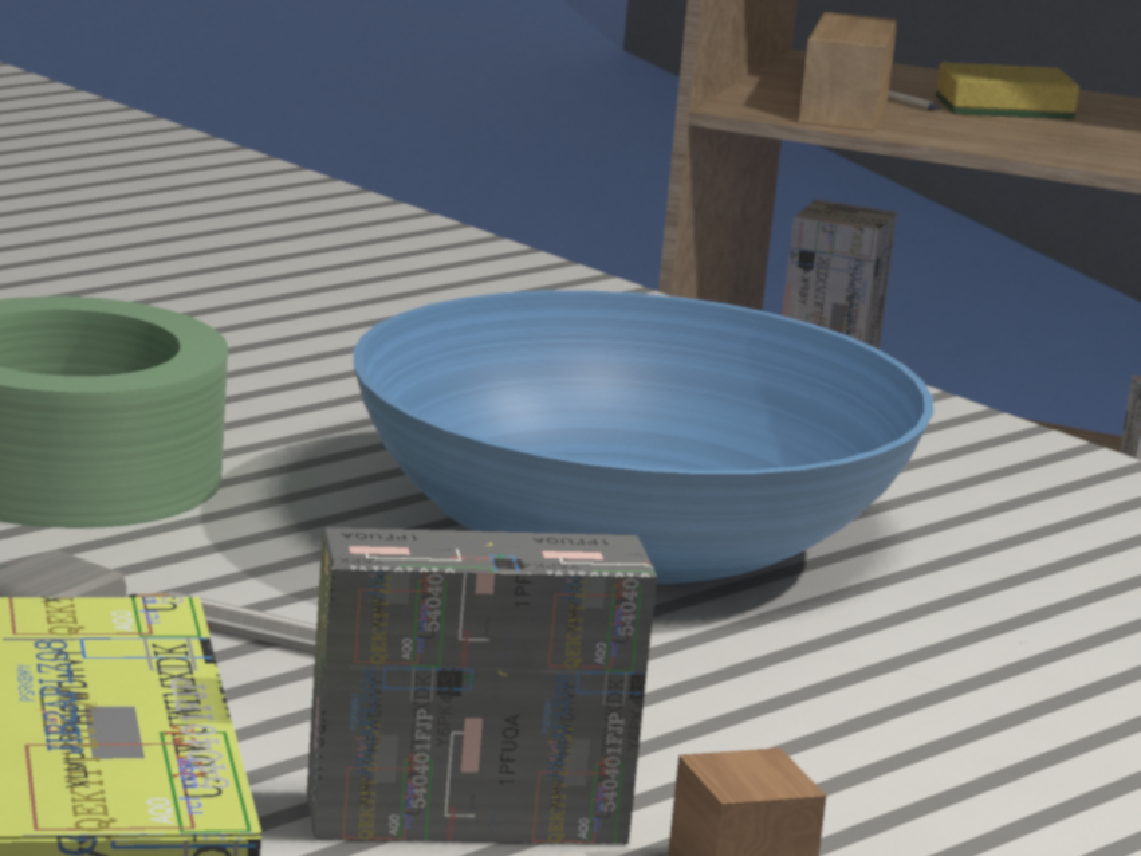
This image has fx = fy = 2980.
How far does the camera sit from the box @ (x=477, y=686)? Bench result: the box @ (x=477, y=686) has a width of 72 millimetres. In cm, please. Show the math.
Physical size = 7.2 cm (as stated)
Edge pixels: (312, 683), (643, 691)
Apparent size = sqrt((643 - 312)**2 + (691 - 683)**2) = 331 px
Depth = focal length * physical size / apparent size = 2980 * 7.2 / 331 = 64.8 cm
